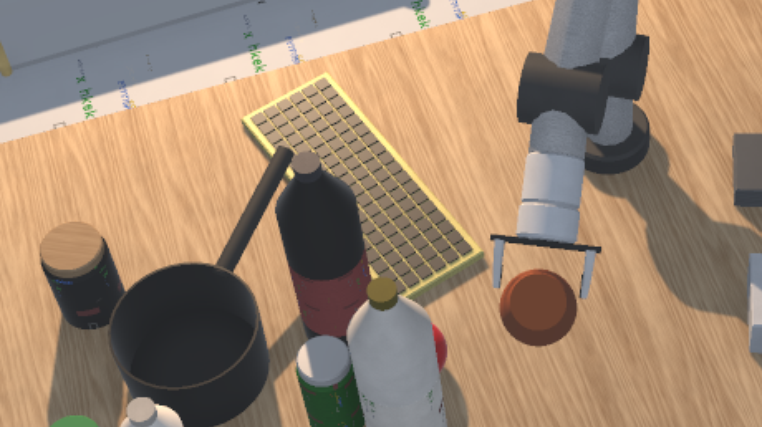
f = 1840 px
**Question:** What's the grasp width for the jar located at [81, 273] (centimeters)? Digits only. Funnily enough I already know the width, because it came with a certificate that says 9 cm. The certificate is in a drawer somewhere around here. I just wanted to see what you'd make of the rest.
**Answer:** 9

